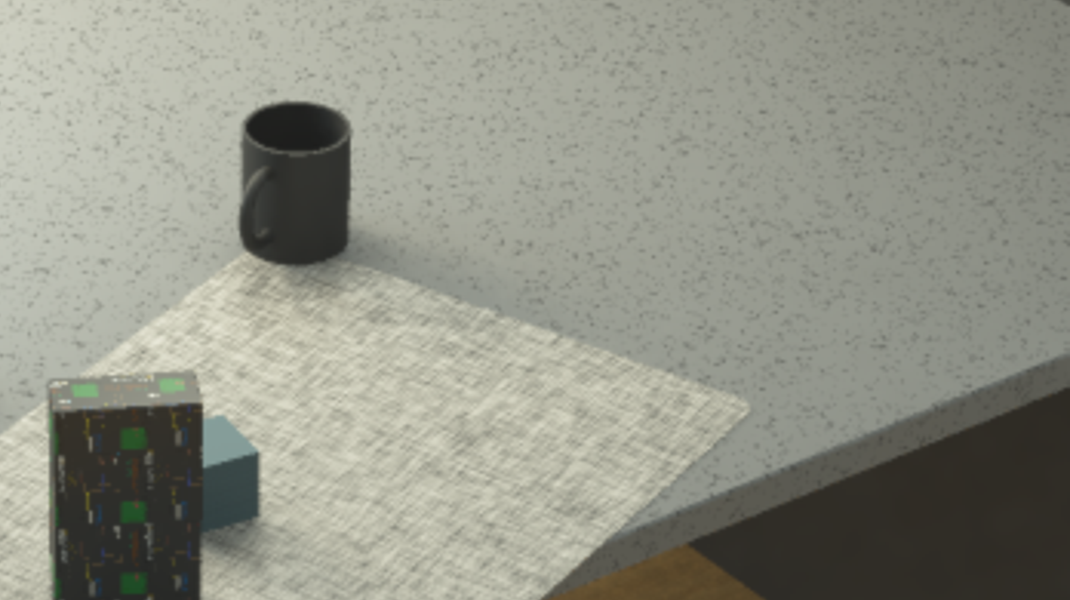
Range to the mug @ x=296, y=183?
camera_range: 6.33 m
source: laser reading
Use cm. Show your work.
Distance ~ 633.0 cm, as given
So the depth is 633.0 cm.
